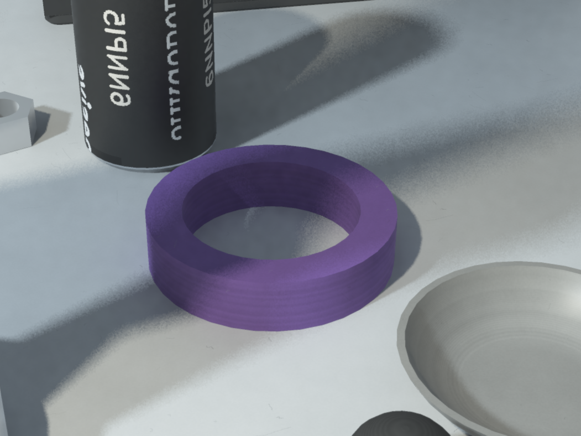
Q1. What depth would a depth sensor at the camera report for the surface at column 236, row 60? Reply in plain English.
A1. 665 mm, roughly.

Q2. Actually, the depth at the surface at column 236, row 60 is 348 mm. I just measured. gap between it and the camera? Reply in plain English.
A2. Depth: 348 mm.

